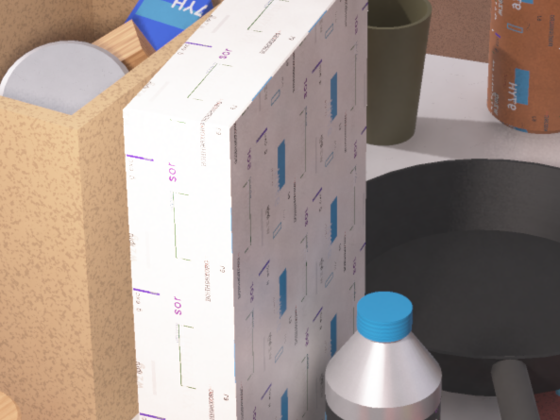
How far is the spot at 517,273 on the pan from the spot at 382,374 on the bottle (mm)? ~310 mm
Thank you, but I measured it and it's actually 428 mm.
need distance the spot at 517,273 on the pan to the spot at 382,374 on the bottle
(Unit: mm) 428 mm
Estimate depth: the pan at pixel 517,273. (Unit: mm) ~2095 mm
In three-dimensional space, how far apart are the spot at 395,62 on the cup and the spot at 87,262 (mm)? ~566 mm
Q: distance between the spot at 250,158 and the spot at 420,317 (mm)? ~547 mm
